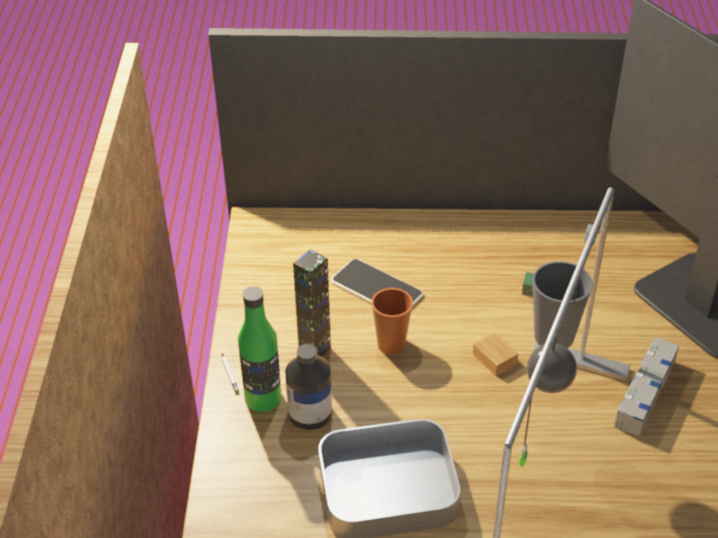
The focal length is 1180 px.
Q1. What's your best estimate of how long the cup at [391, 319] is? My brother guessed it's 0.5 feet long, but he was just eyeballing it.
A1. 0.4 feet

